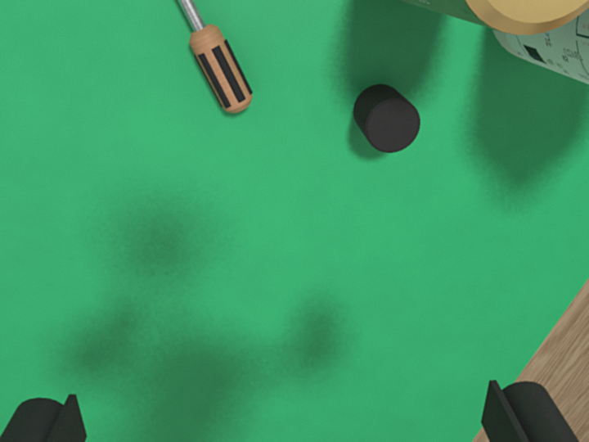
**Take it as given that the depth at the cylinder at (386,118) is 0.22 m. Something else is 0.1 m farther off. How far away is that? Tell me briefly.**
It works out to 0.32 m.

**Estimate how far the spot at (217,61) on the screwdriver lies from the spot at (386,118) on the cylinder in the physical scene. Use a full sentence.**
Measured point to point, the spot at (386,118) on the cylinder and the spot at (217,61) on the screwdriver are 0.075 m apart.

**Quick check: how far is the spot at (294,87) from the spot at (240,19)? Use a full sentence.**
The straight-line distance between the spot at (294,87) and the spot at (240,19) is 0.038 m.

